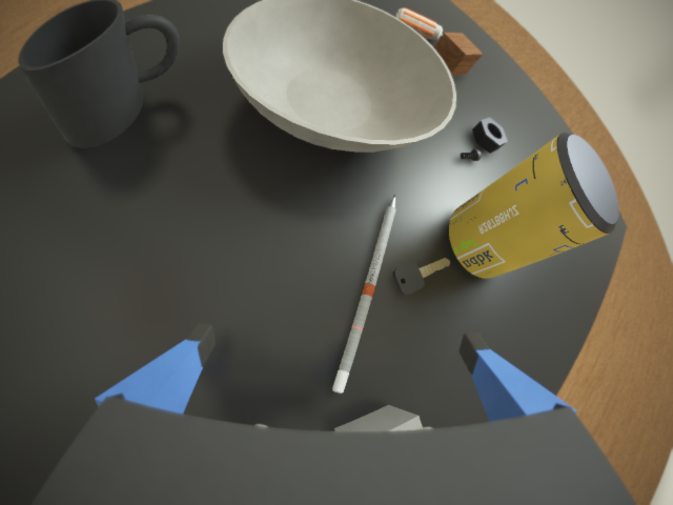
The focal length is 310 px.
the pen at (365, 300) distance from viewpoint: 19.8 centimetres
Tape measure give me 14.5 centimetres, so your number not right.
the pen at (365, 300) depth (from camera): 14.5 centimetres
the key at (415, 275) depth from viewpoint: 15.9 centimetres
